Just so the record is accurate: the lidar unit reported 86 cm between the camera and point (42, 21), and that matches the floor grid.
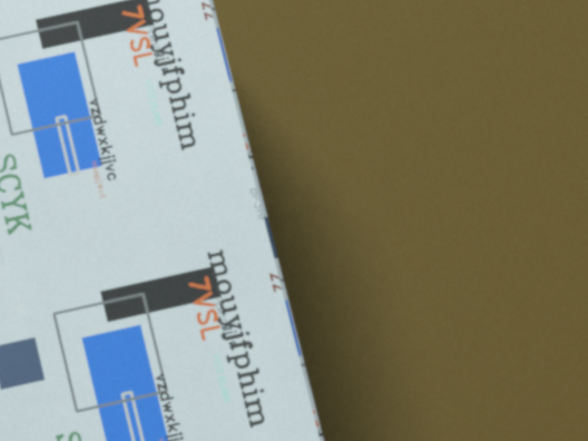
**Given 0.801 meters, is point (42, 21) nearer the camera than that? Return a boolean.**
false

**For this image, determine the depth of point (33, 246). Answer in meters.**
approx. 0.845 meters

